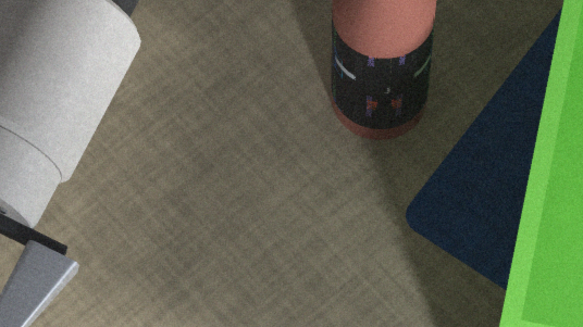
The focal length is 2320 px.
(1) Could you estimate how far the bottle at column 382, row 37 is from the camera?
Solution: Seen from the camera, the bottle at column 382, row 37 lies at a depth of 133.8 centimetres.
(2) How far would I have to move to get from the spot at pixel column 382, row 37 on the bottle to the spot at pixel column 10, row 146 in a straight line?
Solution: From the spot at pixel column 382, row 37 on the bottle to the spot at pixel column 10, row 146 it is 35.1 centimetres.
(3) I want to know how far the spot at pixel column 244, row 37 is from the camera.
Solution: Relative to the camera, the spot at pixel column 244, row 37 sits at a depth of 148.7 centimetres.
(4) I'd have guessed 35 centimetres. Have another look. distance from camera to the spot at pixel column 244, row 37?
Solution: The spot at pixel column 244, row 37 has a depth from the camera of 148.7 centimetres.
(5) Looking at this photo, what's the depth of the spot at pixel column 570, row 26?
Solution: The camera depth at the spot at pixel column 570, row 26 is 129.4 centimetres.
